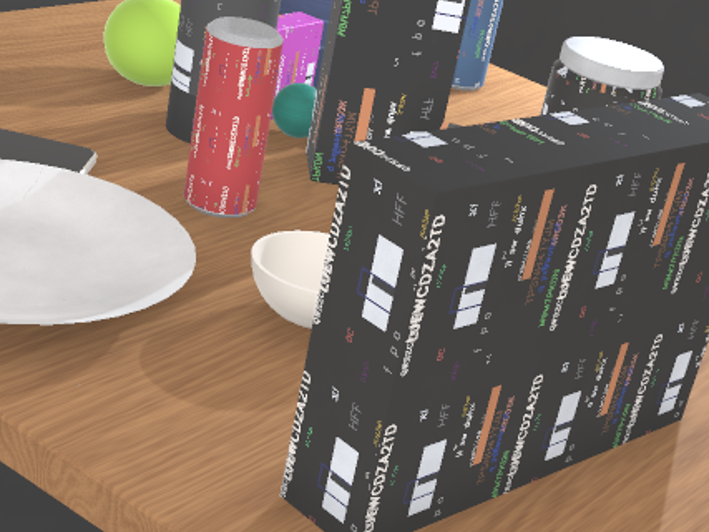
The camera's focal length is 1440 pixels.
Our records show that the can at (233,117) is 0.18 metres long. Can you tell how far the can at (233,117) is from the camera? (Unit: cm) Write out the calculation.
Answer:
Physical size = 18.0 cm (from the question)
Edges: (215, 215), (247, 19)
Apparent size = √((247 − 215)² + (215 − 19)²) = 199 px
Distance from the camera = focal length × physical size / apparent size = 1440 × 18.0 / 199 = 130.3 cm
